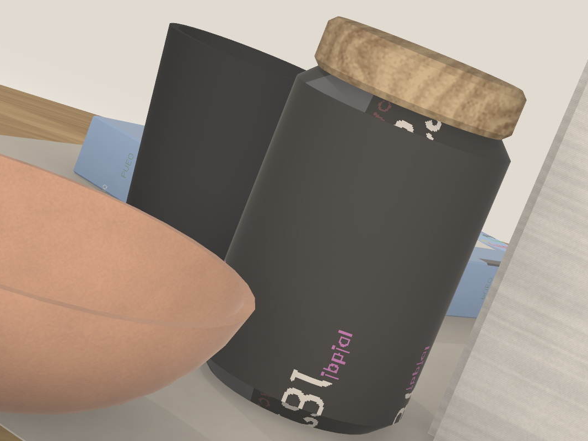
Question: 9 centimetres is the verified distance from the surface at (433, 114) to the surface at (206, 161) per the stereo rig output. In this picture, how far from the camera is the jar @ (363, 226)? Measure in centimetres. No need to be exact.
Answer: ~30 centimetres

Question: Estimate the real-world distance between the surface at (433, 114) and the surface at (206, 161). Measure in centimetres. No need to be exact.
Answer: 9 centimetres

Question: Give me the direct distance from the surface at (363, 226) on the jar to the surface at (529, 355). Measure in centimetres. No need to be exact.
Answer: ~6 centimetres

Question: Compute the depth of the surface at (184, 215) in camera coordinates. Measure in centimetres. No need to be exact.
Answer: ~38 centimetres

